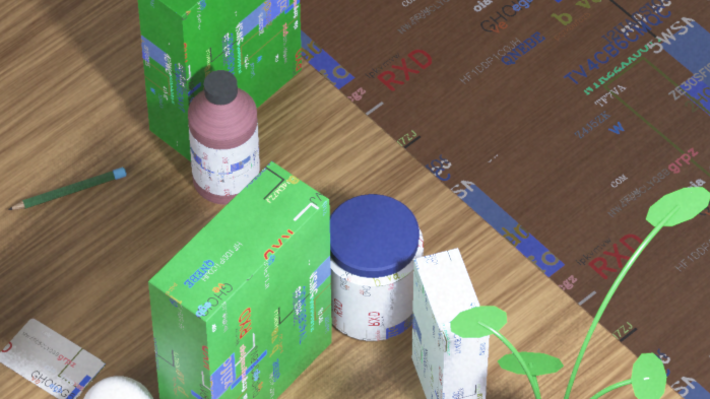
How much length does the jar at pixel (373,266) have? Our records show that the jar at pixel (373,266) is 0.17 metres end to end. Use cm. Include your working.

Actual size ≈ 17.0 cm (your figure)
Answer: 17.0 cm
